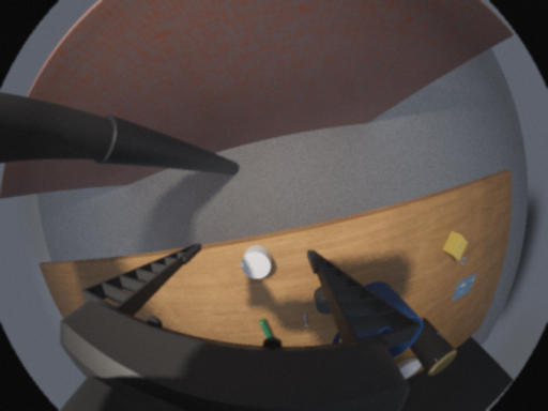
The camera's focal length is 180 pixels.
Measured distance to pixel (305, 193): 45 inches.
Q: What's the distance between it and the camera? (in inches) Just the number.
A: 45
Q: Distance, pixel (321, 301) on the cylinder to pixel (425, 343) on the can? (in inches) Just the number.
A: 9.7
